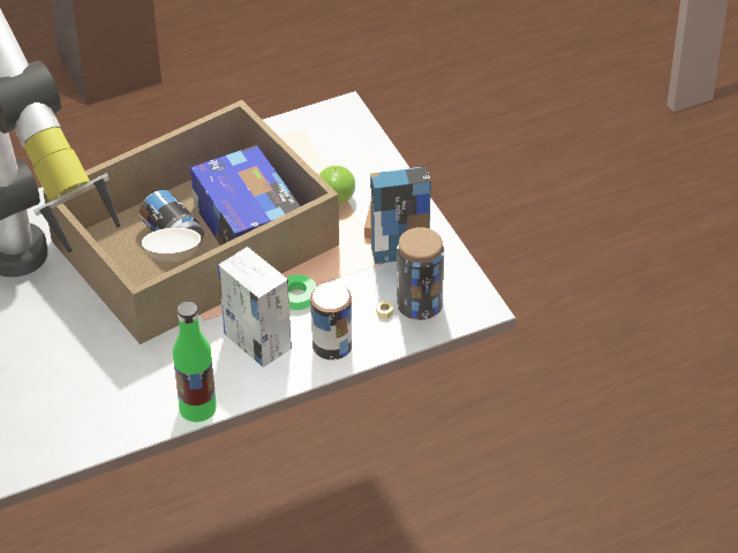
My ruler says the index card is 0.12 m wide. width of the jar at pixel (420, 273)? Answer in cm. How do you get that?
Depth ≈ 327.0 cm
Edge pixels: (397, 273), (443, 273)
Apparent size = 443 - 397 = 46 px
Focal length ≈ 2000 px
Physical size = depth · apparent size / focal length = 327.0 · 46 / 2000 = 7.5 cm
